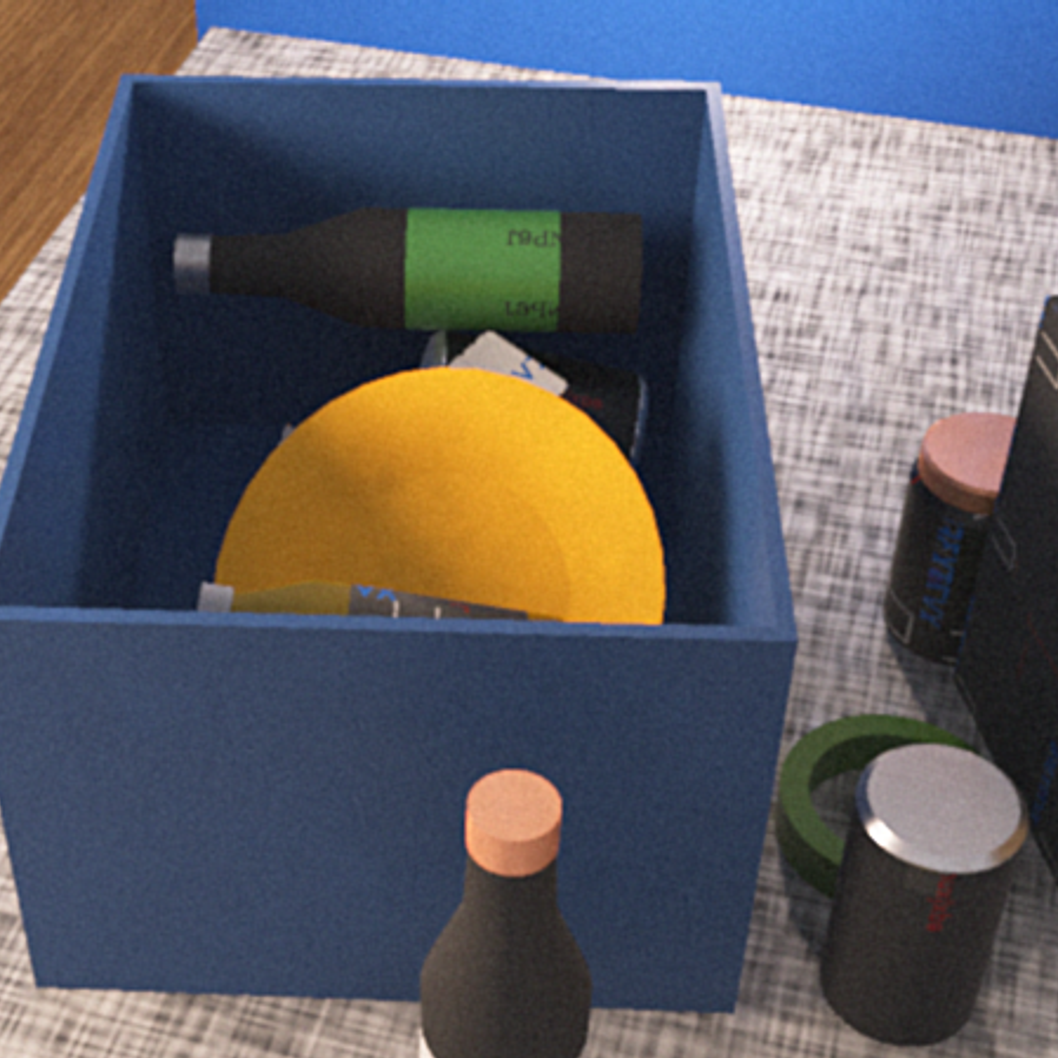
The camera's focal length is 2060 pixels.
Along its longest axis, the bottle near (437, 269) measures 23 centimetres.
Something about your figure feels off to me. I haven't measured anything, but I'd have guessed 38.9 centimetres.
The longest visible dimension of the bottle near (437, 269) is 23 centimetres.
